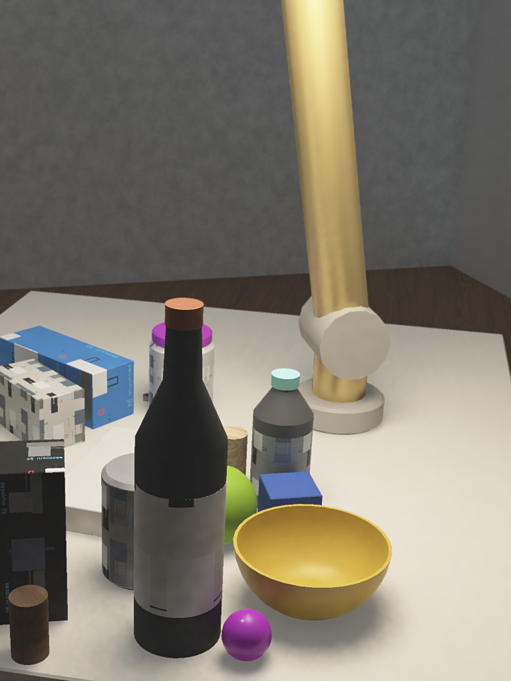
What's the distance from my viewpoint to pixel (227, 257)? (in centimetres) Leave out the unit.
477.8
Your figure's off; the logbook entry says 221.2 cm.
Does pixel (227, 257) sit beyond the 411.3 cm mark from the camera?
no
